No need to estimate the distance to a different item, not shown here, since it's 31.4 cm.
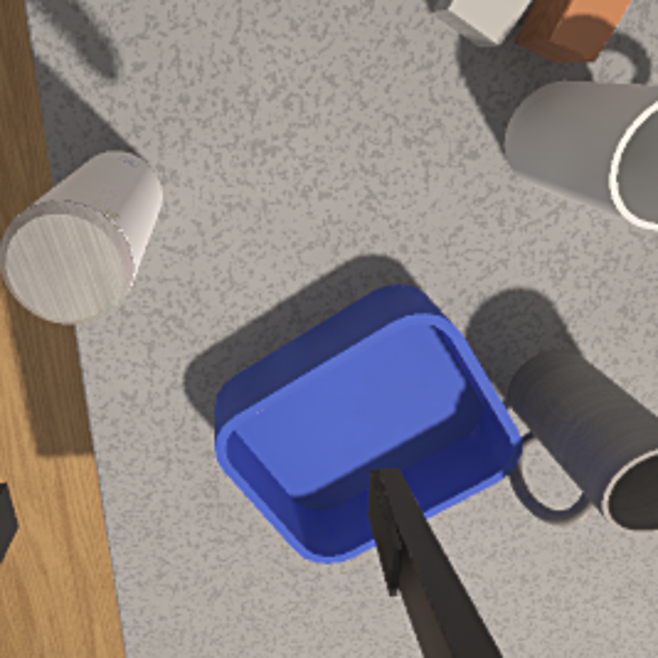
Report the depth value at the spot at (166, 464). 41.4 cm.
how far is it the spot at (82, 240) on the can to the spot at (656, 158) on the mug 30.7 cm.
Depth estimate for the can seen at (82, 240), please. 19.2 cm.
